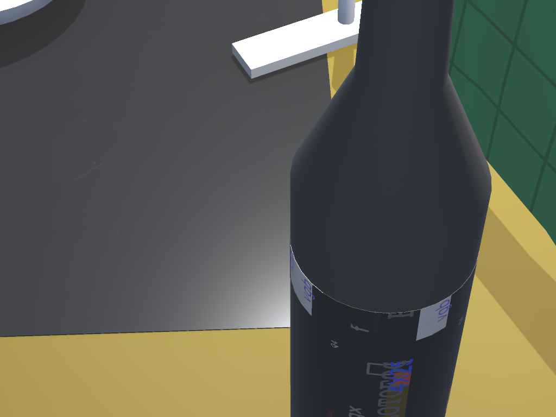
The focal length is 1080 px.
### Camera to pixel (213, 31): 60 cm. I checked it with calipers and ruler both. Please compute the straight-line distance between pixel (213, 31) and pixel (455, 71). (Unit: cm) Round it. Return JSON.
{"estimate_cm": 17}

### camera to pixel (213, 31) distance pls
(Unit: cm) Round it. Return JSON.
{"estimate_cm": 60}

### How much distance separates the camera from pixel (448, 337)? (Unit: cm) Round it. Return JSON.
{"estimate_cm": 35}

